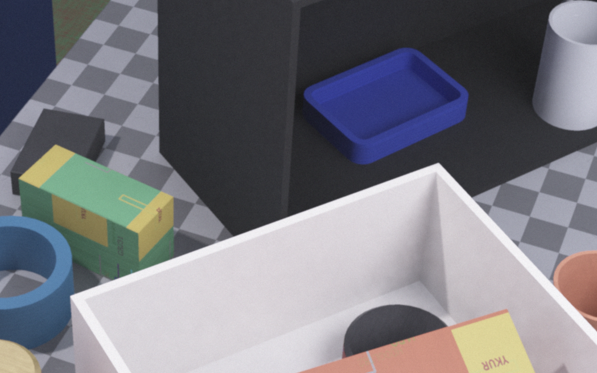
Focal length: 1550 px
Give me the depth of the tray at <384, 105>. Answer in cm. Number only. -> 138.9
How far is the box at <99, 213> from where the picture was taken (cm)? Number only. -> 118.4
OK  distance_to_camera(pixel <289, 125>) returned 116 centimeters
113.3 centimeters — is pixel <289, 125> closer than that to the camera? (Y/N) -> N
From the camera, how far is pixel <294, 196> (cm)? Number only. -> 134.3
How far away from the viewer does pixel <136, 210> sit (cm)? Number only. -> 122.9
